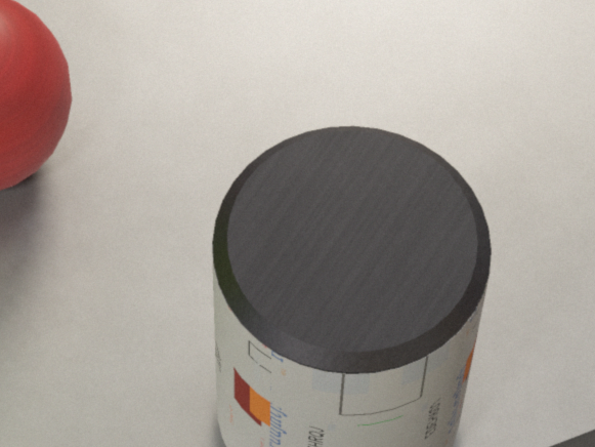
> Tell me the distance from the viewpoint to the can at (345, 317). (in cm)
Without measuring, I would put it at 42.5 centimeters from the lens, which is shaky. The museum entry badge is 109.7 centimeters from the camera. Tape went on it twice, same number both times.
58.6 centimeters
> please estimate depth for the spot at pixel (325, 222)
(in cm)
59.9 centimeters
